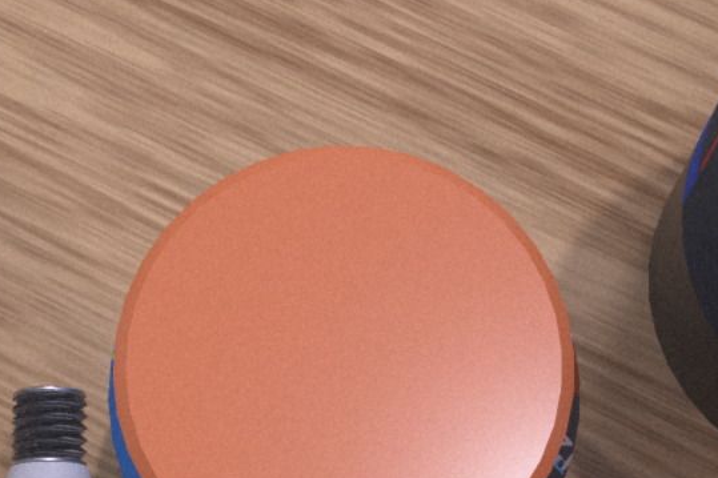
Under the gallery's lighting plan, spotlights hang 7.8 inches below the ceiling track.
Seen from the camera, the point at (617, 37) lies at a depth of 15.4 inches.
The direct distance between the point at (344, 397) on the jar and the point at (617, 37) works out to 5.6 inches.
